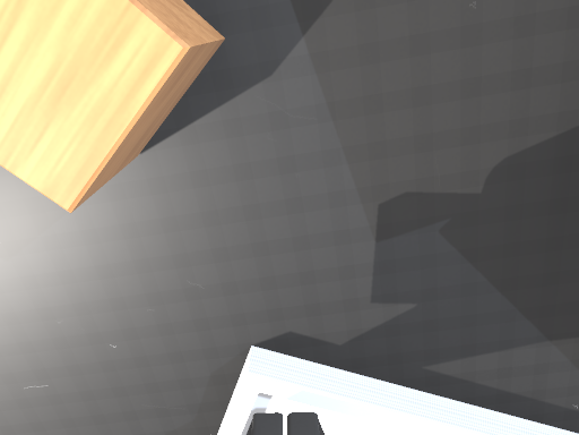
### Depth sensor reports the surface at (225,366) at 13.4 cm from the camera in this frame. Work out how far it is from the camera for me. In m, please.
0.134

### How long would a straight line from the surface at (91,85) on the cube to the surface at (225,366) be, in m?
0.098

